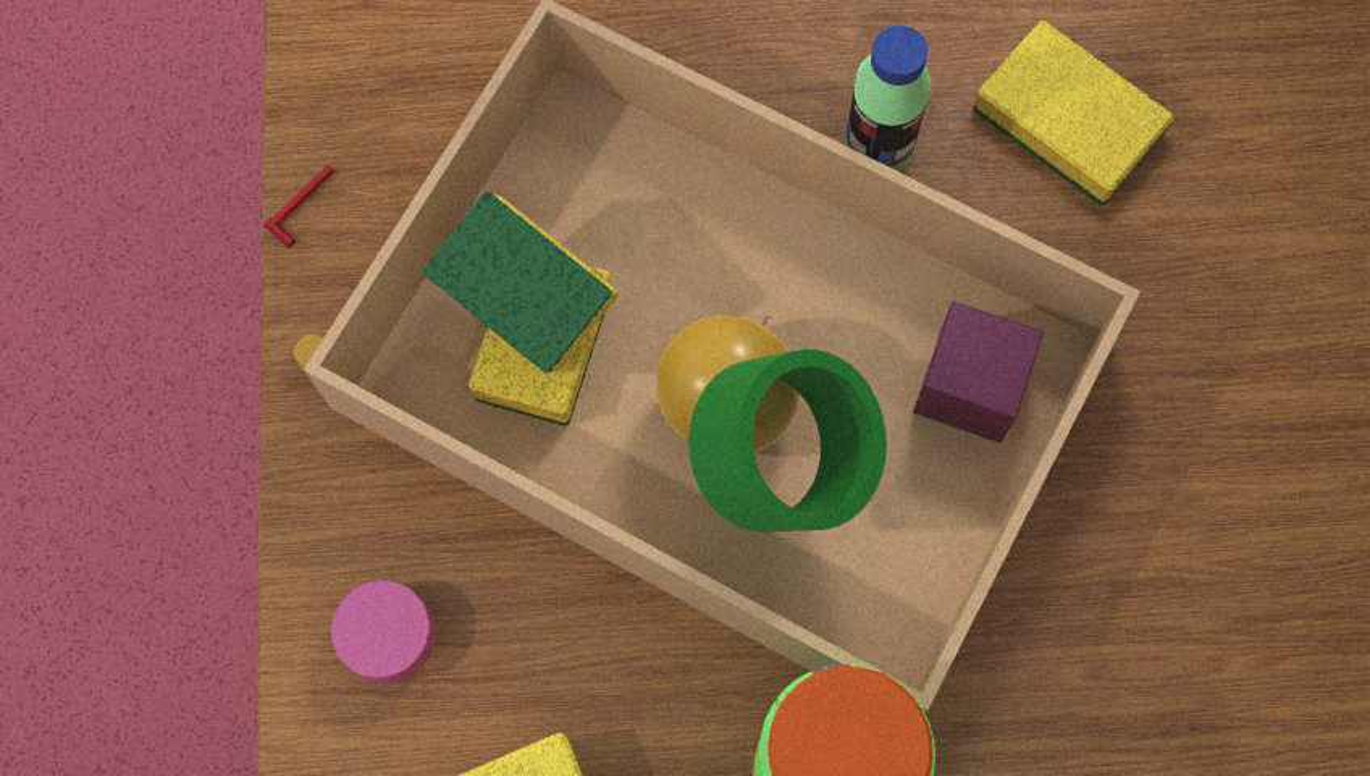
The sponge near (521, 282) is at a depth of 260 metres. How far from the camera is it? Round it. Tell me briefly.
260 metres can't be right. It looks like about 0.95 metres.
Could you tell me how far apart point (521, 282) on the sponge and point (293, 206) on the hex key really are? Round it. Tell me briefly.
Approximately 0.18 metres.
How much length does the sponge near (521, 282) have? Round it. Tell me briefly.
Looks like 0.09 metres.
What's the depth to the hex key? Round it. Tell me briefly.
The camera is 1.05 metres from the hex key.
